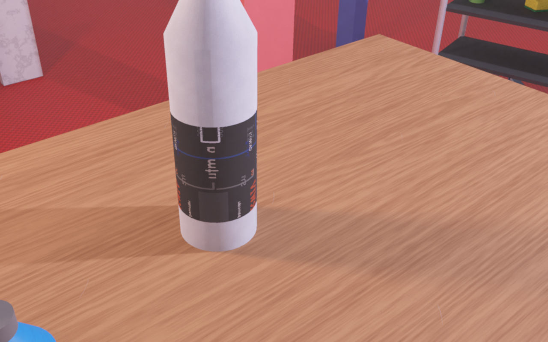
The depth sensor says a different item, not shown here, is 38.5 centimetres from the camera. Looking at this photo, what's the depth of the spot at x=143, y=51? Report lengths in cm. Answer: About 286.6 centimetres.
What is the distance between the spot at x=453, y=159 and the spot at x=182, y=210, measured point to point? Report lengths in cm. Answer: About 39.9 centimetres.
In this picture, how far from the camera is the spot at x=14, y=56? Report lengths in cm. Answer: About 246.3 centimetres.
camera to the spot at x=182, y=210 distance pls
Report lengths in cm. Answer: About 62.7 centimetres.
